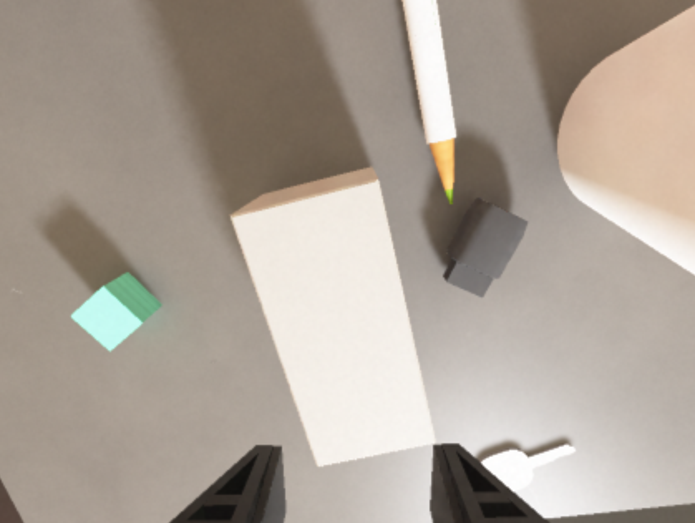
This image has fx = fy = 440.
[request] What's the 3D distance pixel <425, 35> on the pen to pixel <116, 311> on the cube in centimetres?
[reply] 14.9 cm
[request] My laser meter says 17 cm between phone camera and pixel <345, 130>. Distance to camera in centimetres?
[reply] 17 cm
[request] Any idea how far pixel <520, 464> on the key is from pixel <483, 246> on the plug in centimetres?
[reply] 11.8 cm
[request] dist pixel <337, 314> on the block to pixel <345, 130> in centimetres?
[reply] 7.3 cm
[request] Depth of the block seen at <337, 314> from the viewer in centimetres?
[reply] 13.6 cm
